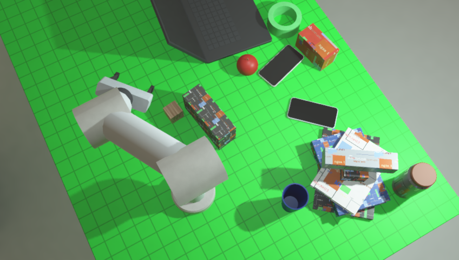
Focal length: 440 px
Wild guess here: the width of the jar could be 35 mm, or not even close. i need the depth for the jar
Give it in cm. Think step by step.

True span ≈ 6.8 cm
Edge pixels: (406, 169), (421, 191)
Span in pixels = √((421 − 406)² + (191 − 169)²) = 27 px
Depth = focal length × true span ÷ span in pixels = 440 × 6.8 ÷ 27 = 110.8 cm
